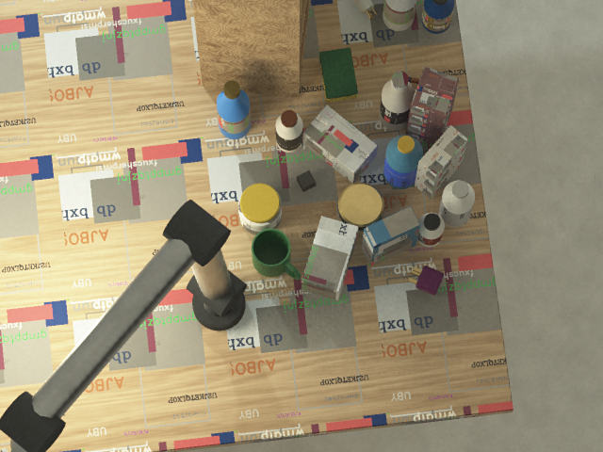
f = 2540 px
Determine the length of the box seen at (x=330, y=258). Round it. 14cm
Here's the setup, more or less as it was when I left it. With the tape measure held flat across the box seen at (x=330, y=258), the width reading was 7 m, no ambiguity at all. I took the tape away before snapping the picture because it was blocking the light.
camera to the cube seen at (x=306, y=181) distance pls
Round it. 470cm
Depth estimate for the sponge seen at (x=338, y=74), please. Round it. 474cm
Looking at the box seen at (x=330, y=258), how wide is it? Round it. 7 m can't be right. It looks like about 7cm.
